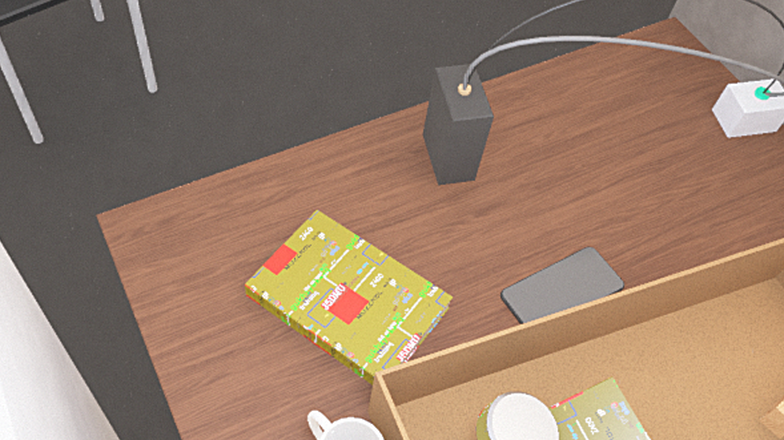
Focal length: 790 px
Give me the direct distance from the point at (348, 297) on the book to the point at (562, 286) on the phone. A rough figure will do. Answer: 29 cm.
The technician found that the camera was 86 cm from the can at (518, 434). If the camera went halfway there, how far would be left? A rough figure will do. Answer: 43 cm.
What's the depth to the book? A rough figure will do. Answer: 105 cm.
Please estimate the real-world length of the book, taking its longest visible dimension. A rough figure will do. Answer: 23 cm.
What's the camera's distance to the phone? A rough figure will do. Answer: 109 cm.
